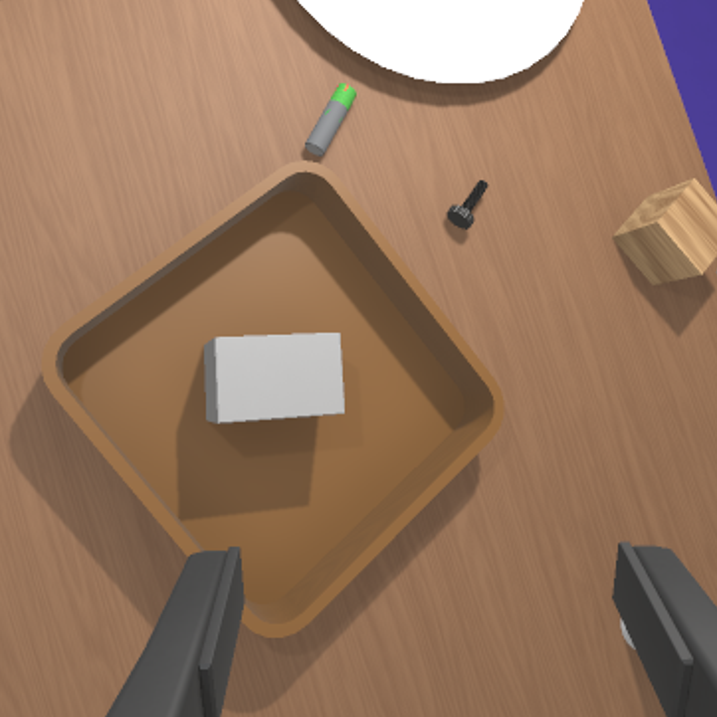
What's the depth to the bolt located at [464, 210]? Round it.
48 cm
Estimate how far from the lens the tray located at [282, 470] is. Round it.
45 cm
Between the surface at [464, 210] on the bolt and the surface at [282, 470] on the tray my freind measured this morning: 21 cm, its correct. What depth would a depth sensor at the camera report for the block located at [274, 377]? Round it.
40 cm
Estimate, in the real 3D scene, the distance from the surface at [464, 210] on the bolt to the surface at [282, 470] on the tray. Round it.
21 cm
